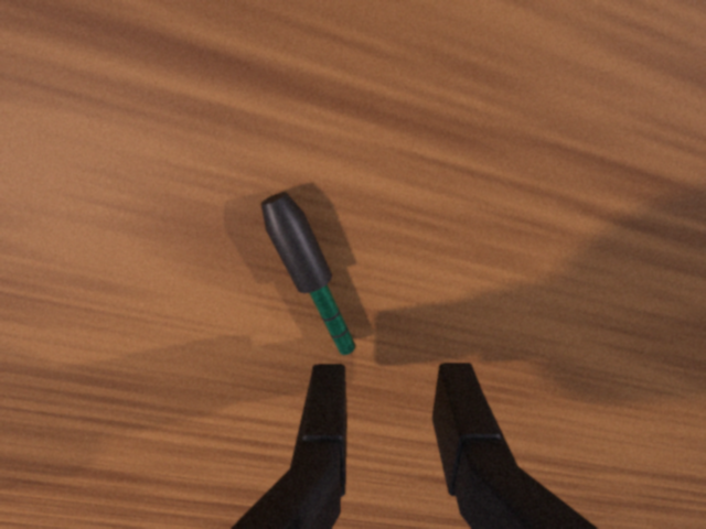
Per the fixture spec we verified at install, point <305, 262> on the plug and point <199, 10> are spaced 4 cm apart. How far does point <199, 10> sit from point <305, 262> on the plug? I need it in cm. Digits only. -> 4
